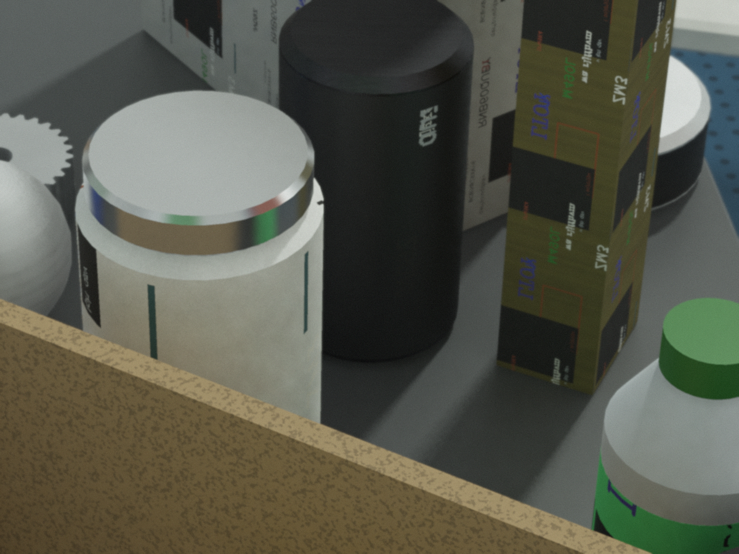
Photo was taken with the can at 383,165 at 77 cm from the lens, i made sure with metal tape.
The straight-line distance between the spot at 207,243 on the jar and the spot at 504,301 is 16 cm.
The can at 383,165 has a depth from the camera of 77 cm.
